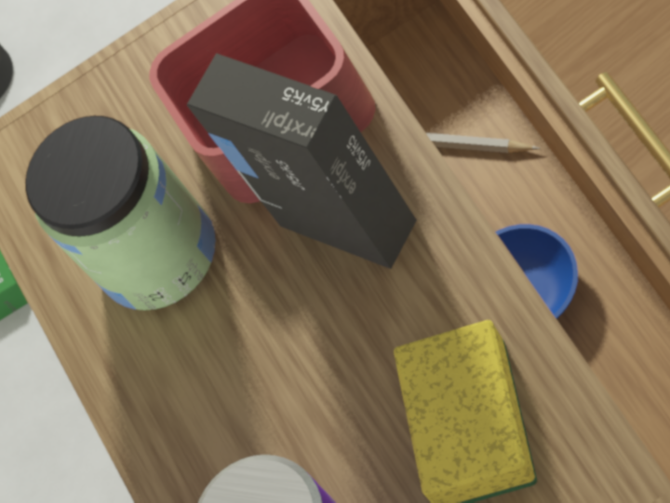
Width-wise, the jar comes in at 0.3 ft.
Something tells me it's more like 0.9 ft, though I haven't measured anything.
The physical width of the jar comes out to 0.3 ft.
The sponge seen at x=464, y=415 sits 4.1 ft from the camera.
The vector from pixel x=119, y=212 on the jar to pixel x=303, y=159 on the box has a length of 0.4 ft.
